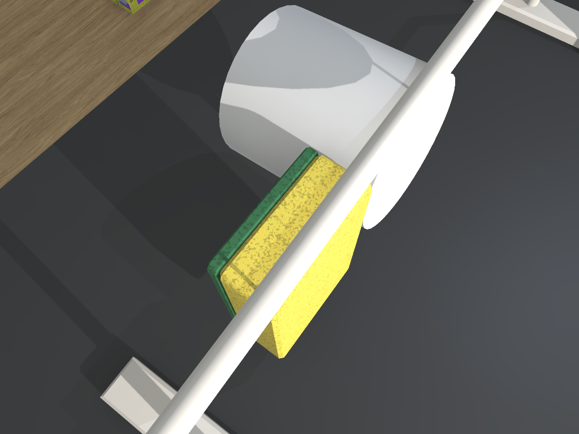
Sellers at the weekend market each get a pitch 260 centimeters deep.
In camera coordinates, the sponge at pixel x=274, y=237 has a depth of 20.1 centimeters.
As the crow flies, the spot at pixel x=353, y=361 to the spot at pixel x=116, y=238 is 19 centimeters.
